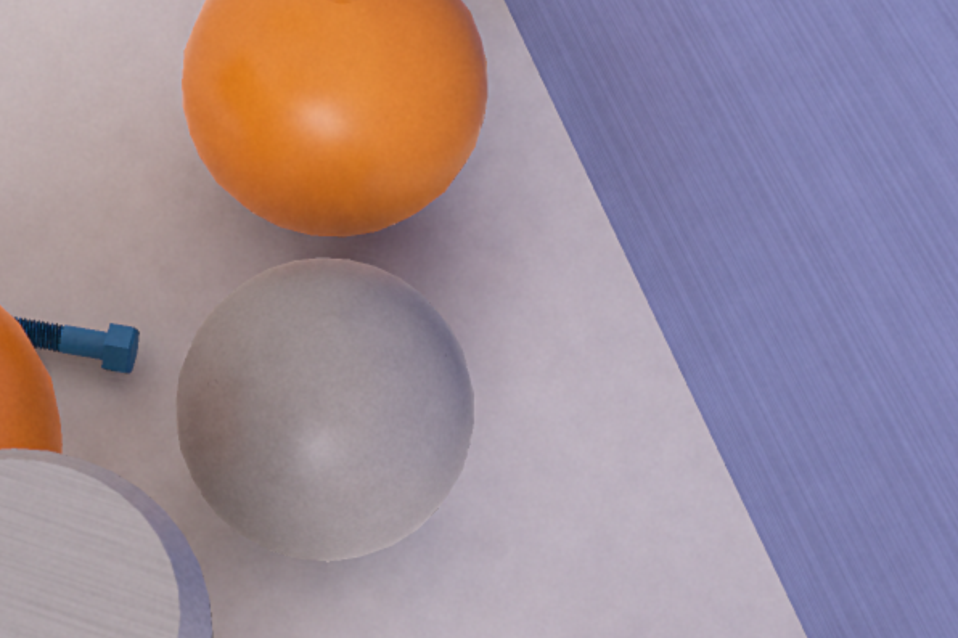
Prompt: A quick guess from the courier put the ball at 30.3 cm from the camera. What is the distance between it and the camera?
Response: Approximately 39 cm

